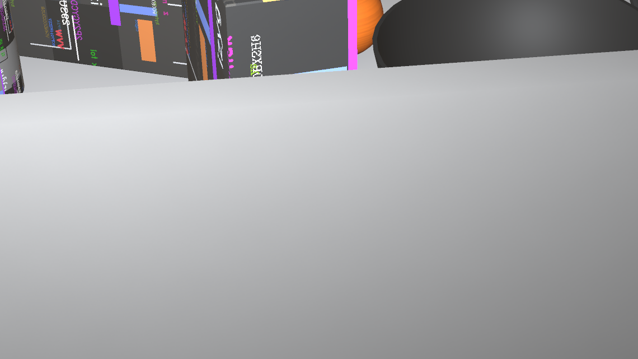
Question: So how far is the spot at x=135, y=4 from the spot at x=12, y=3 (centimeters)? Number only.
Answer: 9.8

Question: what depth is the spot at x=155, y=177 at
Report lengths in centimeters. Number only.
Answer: 47.2

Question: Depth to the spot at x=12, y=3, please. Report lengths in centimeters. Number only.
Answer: 97.3

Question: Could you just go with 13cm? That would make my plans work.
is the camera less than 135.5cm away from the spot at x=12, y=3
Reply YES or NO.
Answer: YES

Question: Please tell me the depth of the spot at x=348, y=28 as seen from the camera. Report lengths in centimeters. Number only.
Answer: 62.2

